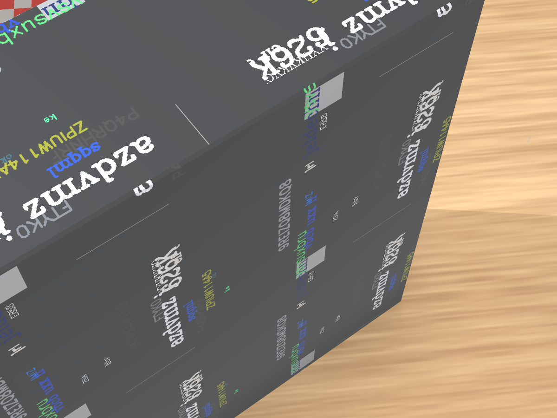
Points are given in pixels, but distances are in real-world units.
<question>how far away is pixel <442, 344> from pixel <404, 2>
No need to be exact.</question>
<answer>19 cm.</answer>
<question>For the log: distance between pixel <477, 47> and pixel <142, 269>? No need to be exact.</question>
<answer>29 cm.</answer>
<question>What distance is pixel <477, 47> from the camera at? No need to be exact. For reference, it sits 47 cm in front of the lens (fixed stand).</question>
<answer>47 cm.</answer>
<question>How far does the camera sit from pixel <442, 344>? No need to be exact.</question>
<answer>39 cm.</answer>
